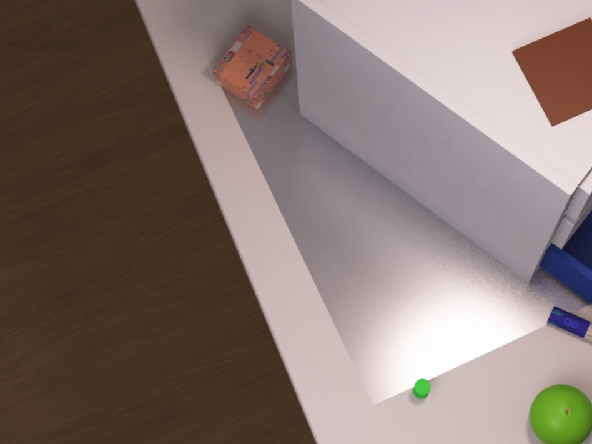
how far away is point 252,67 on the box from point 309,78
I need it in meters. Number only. 0.12
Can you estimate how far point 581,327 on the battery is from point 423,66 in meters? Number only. 0.36
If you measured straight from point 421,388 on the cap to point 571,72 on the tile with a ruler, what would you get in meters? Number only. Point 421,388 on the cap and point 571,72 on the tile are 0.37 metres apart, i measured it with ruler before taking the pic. 0.37
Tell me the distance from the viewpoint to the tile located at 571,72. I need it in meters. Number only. 1.22
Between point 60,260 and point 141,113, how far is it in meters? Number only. 0.28
